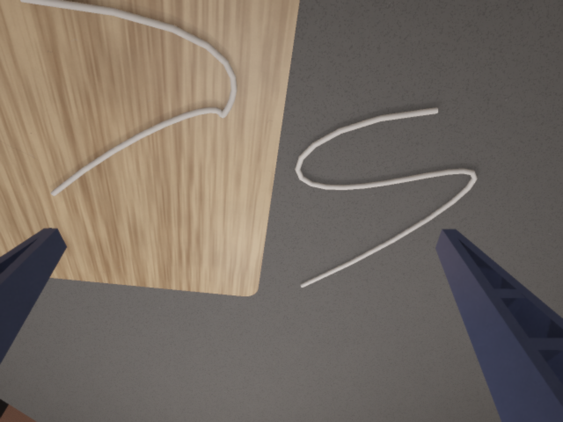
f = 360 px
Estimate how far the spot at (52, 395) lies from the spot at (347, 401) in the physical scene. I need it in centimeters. 41.9 centimetres
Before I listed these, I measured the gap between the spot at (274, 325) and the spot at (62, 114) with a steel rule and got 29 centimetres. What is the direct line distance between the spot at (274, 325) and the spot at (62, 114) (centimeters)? 29 centimetres
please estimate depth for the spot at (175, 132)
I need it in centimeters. 26.4 centimetres
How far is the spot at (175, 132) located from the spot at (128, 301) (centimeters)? 21.4 centimetres
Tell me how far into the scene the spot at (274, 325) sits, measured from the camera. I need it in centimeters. 40.7 centimetres
